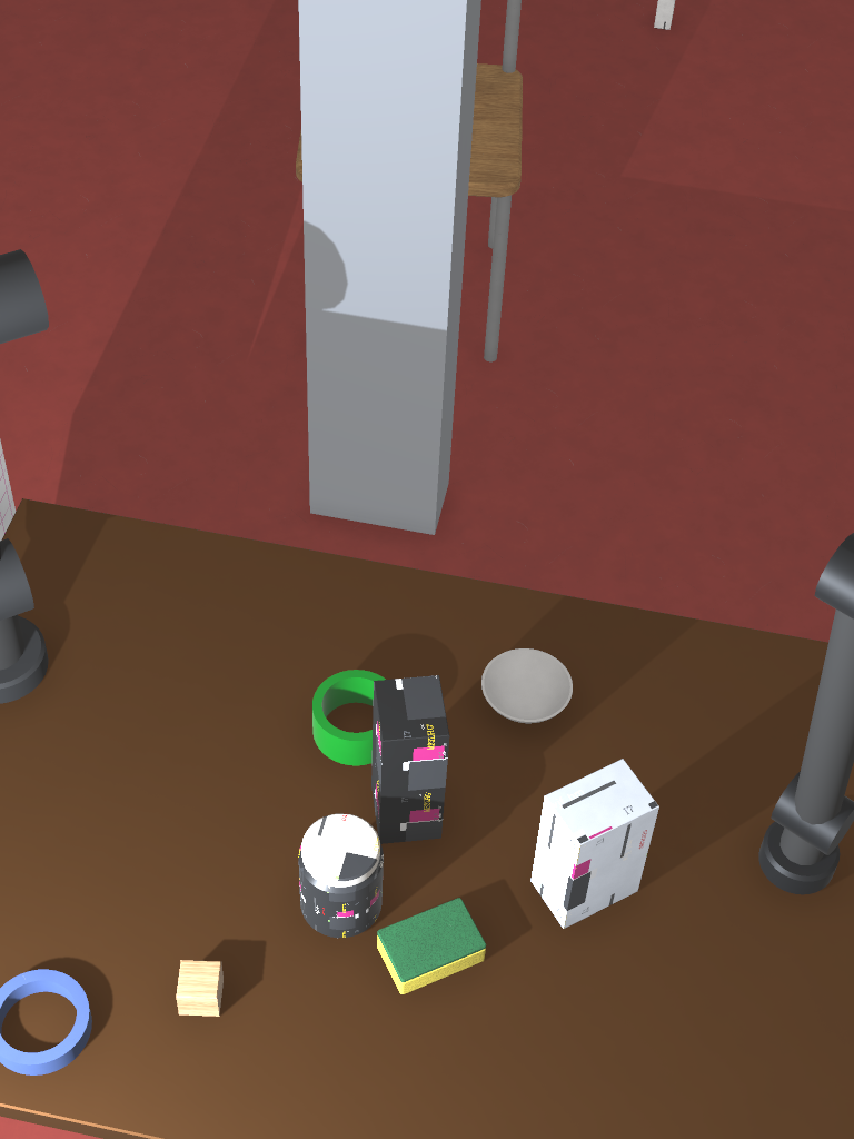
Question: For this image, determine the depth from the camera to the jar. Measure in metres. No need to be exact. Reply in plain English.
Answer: Relative to the camera, the jar sits at a depth of 1.7 metres.

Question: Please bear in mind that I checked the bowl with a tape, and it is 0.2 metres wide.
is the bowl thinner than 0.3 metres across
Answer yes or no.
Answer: yes

